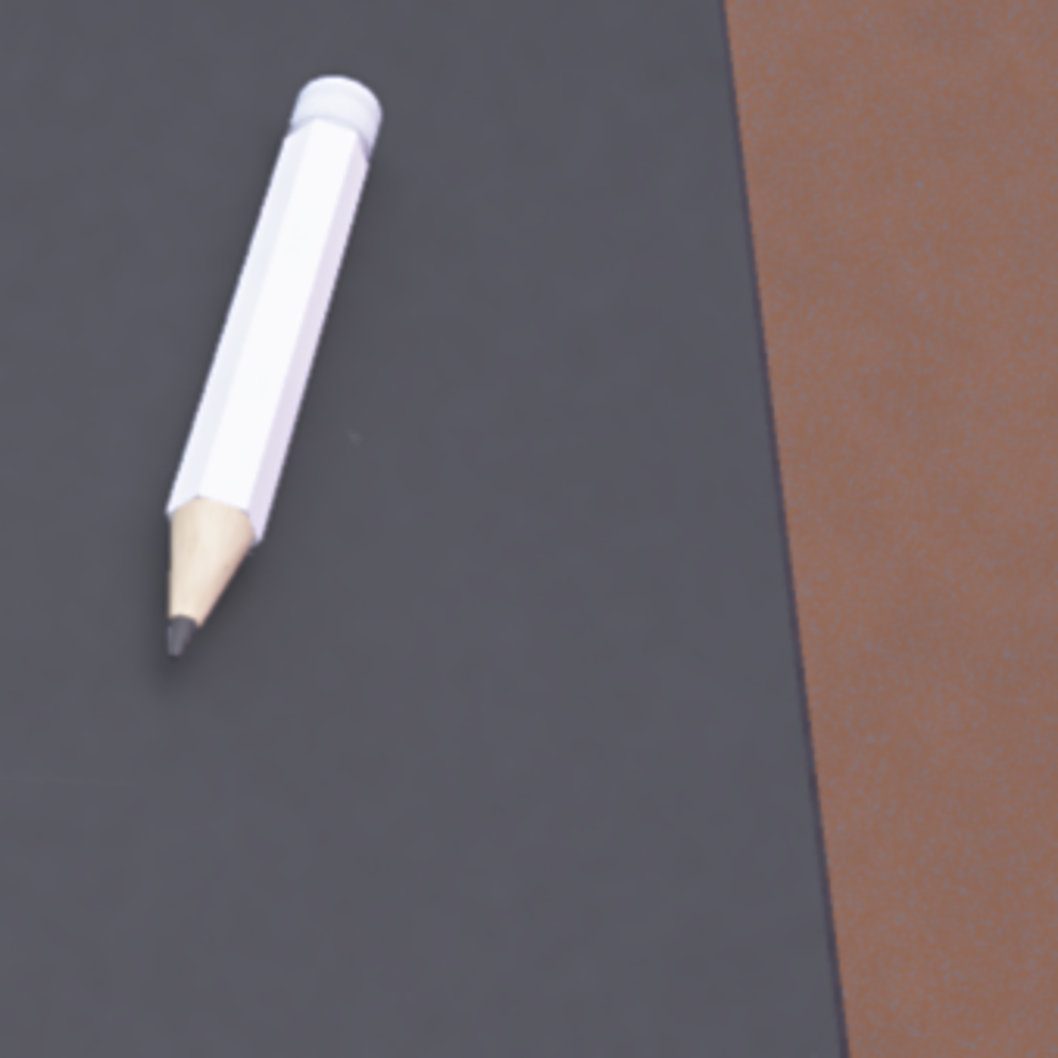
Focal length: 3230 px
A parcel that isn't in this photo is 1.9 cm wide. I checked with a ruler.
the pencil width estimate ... 1 cm
